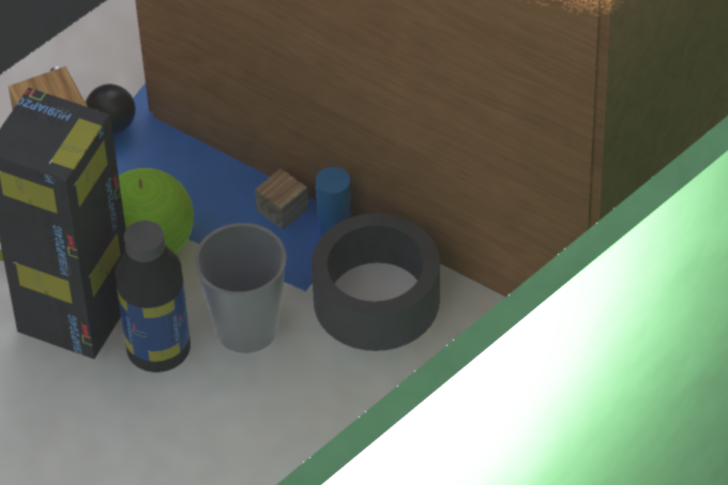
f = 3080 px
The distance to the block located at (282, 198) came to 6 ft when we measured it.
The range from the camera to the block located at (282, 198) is 6 ft.
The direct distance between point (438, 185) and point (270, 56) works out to 0.4 ft.
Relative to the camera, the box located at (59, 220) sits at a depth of 5.5 ft.
